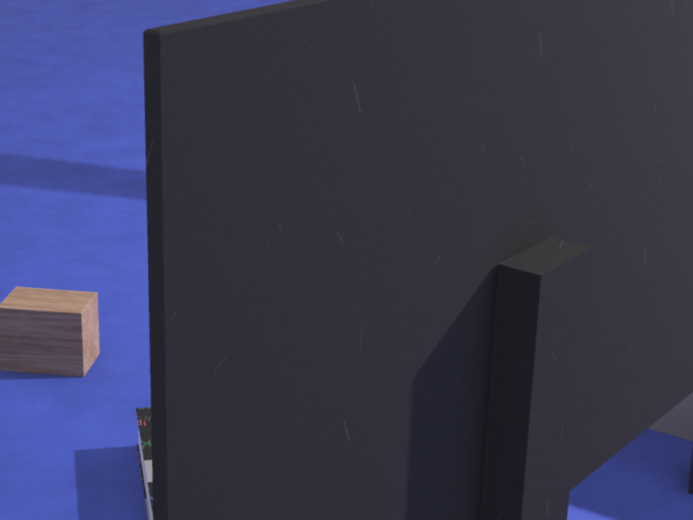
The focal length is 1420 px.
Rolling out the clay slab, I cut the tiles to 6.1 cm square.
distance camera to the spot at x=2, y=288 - 141.9 cm.
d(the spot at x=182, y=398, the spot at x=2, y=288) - 92.1 cm.
